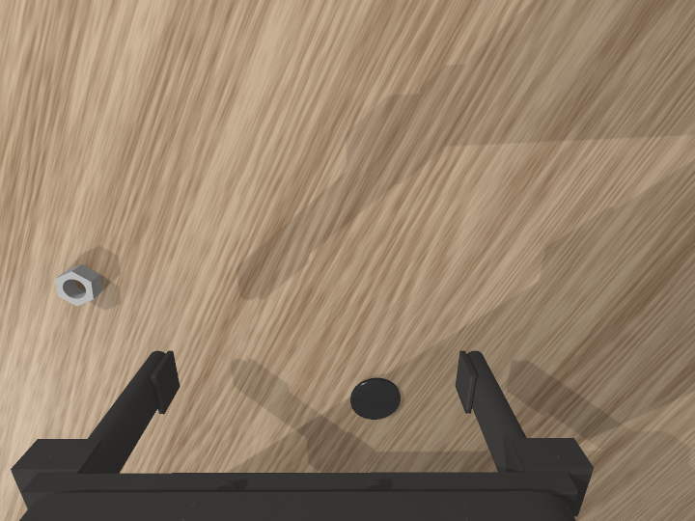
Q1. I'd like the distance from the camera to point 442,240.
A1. About 157 mm

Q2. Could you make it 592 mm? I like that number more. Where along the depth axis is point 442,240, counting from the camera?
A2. About 157 mm

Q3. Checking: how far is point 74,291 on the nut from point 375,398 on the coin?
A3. About 132 mm

